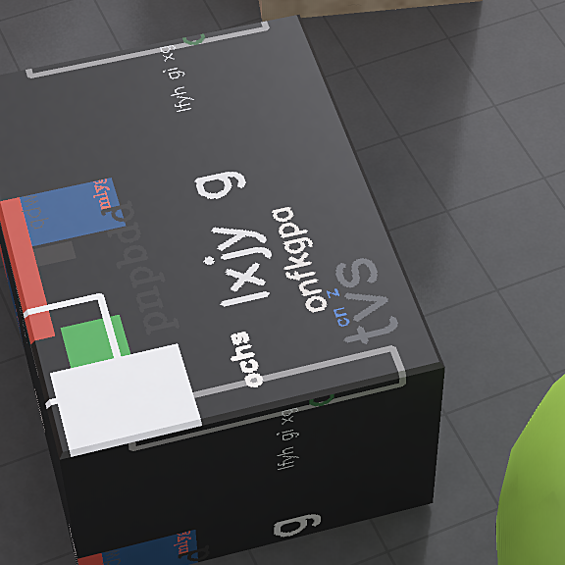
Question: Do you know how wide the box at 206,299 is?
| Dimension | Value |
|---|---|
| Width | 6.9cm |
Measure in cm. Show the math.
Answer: Physical size ≈ 6.9 cm (from the question)
So the width is 6.9 cm.
